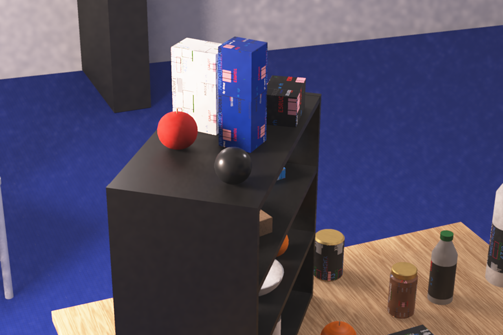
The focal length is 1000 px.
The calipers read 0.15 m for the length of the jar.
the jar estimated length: 0.15 m
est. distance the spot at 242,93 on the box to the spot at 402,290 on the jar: 0.8 m
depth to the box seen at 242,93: 2.14 m
